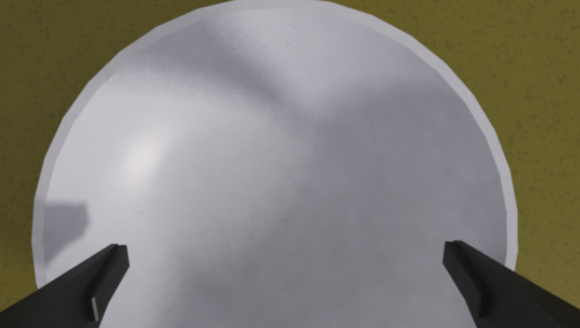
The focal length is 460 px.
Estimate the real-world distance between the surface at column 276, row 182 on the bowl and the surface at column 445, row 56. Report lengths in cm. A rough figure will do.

7 cm

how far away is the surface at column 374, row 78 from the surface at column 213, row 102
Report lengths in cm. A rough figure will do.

5 cm

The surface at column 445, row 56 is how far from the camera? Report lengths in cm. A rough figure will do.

16 cm

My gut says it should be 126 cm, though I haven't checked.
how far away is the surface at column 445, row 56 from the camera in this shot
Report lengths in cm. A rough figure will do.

16 cm

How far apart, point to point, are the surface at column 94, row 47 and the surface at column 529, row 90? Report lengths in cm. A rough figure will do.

15 cm

